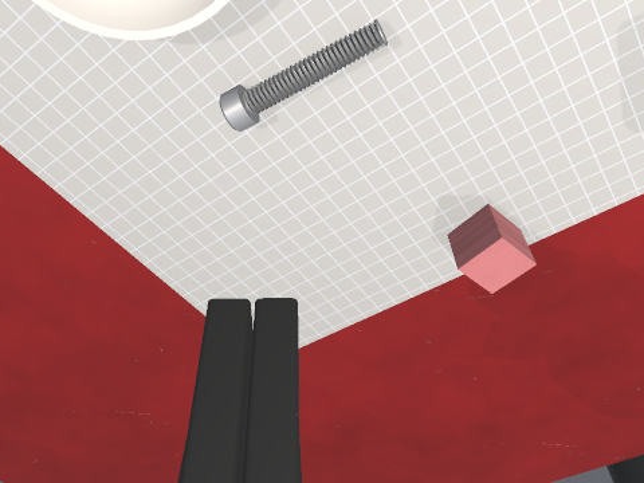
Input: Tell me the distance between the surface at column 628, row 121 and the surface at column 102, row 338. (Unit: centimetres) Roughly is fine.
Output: 27 cm
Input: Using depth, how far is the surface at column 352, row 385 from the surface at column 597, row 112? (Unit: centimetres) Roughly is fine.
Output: 20 cm
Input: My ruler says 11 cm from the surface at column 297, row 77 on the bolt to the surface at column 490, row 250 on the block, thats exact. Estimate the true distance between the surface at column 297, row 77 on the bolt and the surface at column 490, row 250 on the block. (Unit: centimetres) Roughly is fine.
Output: 11 cm
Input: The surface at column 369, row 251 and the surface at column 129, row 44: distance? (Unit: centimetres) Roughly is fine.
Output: 14 cm
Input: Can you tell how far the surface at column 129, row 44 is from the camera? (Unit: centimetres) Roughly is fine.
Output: 21 cm
